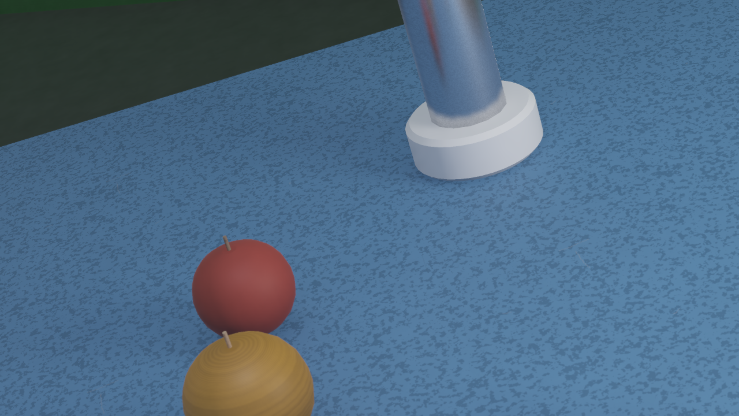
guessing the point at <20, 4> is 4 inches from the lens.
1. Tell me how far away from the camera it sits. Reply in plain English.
Estimated at 154.6 inches.
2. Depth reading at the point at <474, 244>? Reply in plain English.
39.9 inches or so.
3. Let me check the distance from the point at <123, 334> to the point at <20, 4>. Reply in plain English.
~120 inches
